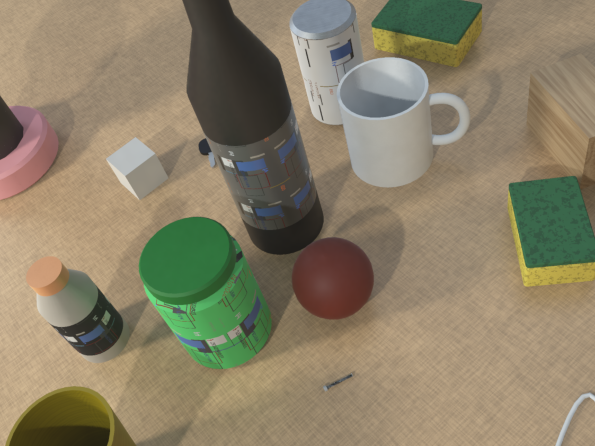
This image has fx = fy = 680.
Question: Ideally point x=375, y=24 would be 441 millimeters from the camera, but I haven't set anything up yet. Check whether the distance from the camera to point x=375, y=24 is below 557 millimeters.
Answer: No

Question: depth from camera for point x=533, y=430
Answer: 500 millimeters

